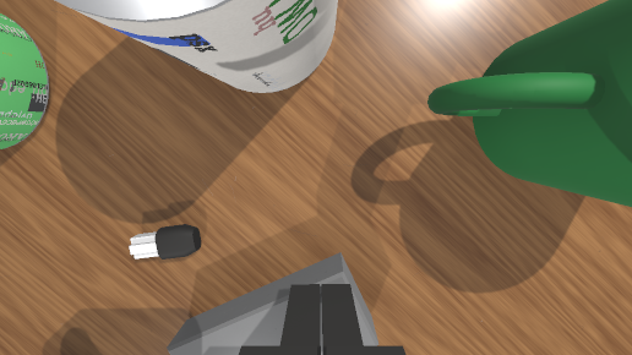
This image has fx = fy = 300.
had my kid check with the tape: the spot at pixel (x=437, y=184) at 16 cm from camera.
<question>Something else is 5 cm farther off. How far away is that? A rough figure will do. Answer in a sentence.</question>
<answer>That would be 21 cm.</answer>
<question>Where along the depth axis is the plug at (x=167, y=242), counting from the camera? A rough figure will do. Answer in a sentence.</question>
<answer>It's 16 cm away.</answer>
